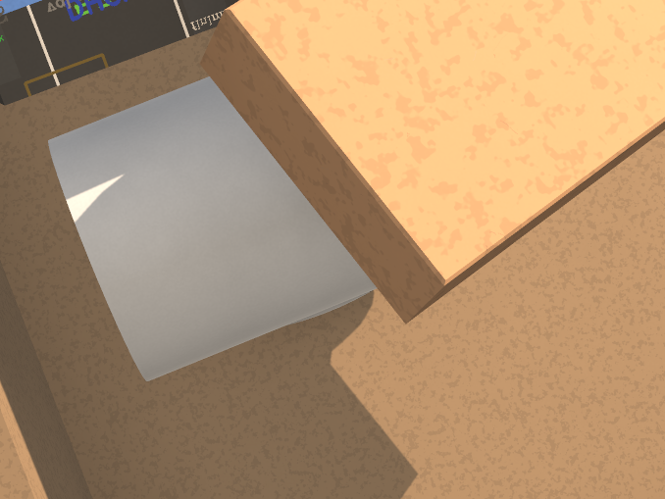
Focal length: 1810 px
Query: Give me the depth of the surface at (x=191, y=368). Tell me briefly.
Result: About 0.56 meters.
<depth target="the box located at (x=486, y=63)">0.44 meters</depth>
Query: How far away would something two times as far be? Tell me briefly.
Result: Going by the figure you gave, it's 0.88 meters.
